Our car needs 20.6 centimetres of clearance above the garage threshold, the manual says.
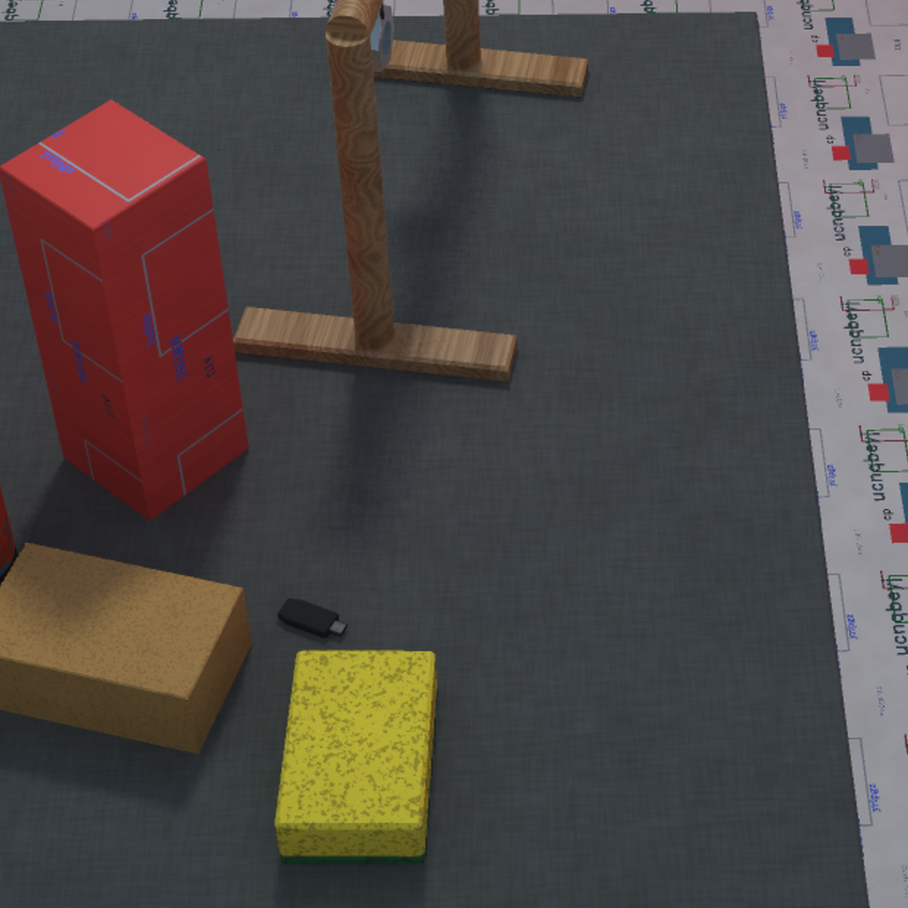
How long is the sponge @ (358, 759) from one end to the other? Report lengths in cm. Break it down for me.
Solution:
Depth ≈ 115.8 cm
Endpoints: (348, 863), (364, 651)
Size in pixels = √((364 − 348)² + (863 − 651)²) = 213 px
Focal length ≈ 2400 px
Actual size = depth × size in pixels / focal length = 115.8 × 213 / 2400 = 10.3 cm
